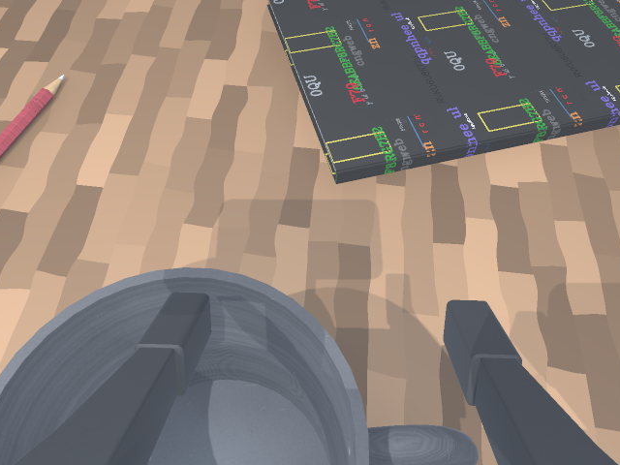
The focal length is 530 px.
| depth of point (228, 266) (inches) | 10 |
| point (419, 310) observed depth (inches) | 10 |
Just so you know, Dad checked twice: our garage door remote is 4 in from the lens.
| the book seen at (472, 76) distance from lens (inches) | 12 |
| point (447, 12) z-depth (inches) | 14 |
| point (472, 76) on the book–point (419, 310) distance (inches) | 6 |
